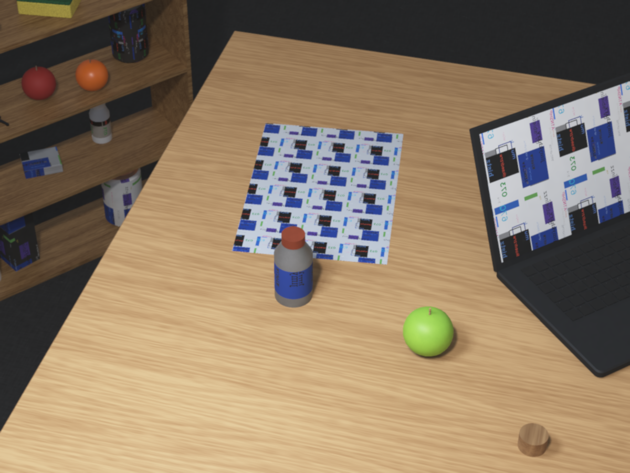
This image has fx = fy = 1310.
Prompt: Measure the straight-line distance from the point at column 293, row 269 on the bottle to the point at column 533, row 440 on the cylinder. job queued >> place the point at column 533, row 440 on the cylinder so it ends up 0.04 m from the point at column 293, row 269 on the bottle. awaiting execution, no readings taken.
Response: 0.37 m

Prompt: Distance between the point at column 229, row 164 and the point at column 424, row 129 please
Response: 0.31 m

